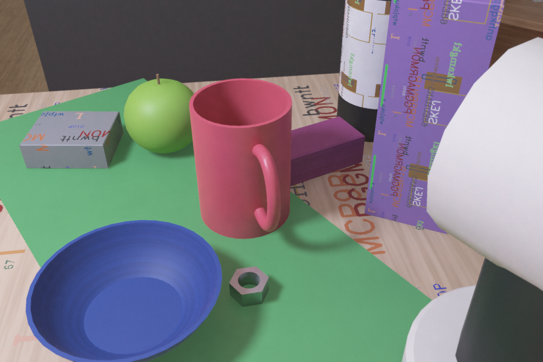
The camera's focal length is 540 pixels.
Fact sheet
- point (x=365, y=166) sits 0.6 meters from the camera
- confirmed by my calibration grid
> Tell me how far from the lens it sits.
0.6 meters
